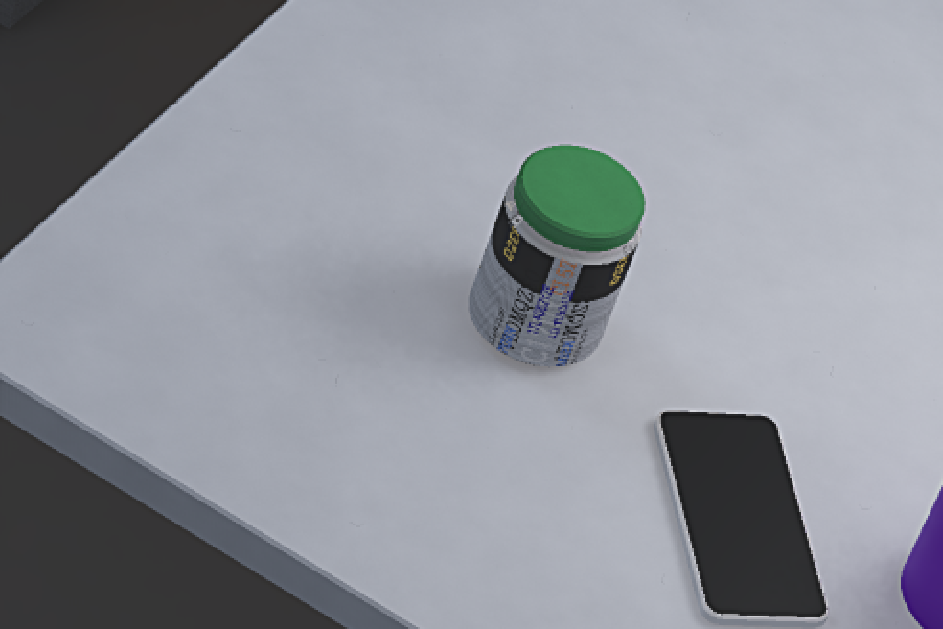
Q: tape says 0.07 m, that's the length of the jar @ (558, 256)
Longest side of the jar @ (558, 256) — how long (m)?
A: 0.07
